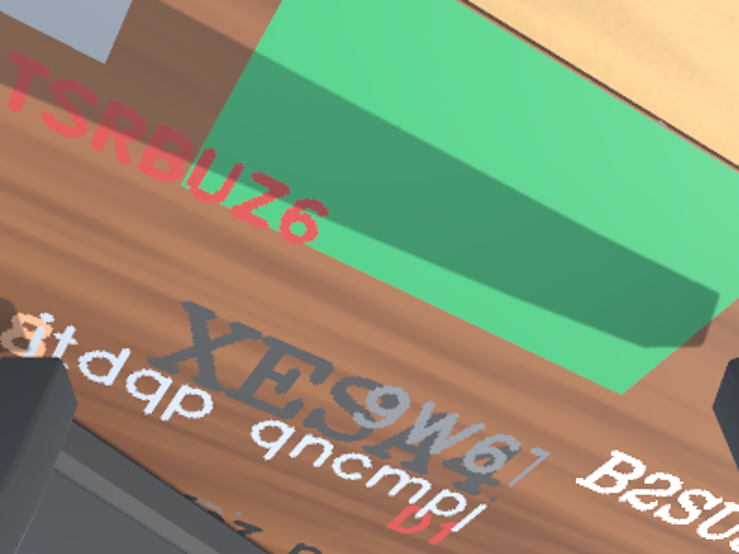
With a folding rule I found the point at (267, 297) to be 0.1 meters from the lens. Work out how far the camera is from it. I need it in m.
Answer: Along the camera's viewing axis, the point at (267, 297) is 0.1 meters out.
